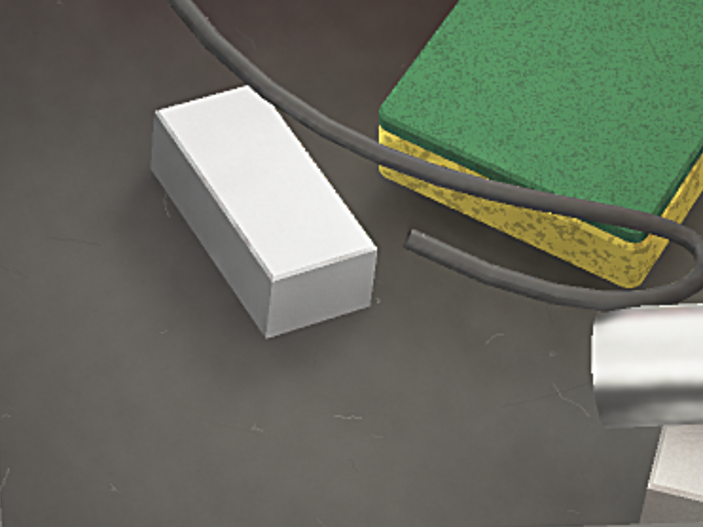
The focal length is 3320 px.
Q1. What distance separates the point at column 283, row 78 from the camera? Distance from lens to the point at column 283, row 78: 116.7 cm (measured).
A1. 116.7 cm

